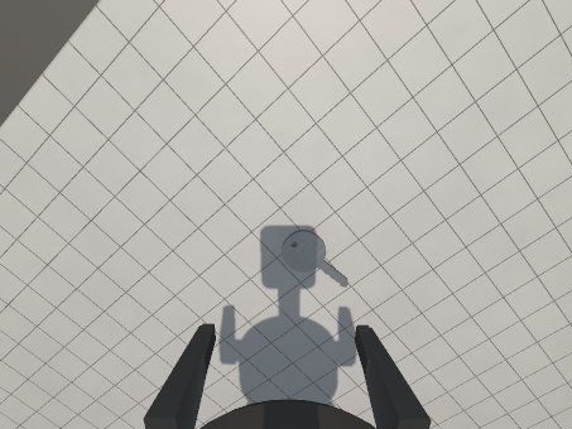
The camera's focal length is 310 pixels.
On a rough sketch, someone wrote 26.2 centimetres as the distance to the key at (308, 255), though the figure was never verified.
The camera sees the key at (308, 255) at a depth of 19.9 centimetres.
